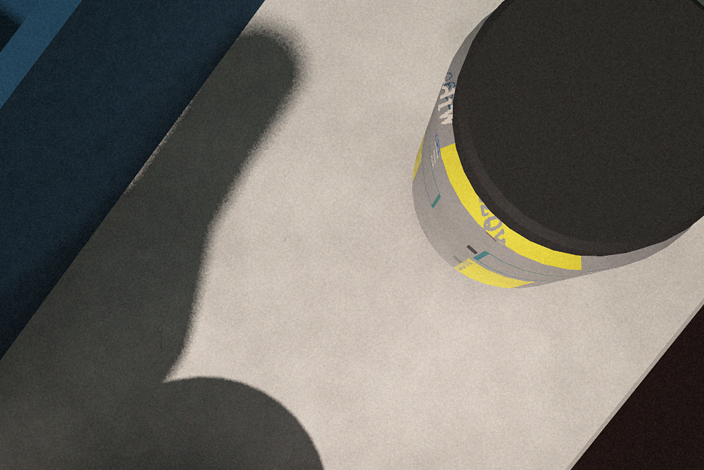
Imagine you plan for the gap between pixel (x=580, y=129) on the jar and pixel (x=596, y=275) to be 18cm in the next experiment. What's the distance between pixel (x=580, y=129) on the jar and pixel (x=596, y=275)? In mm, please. 134 mm.
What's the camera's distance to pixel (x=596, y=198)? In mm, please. 206 mm.
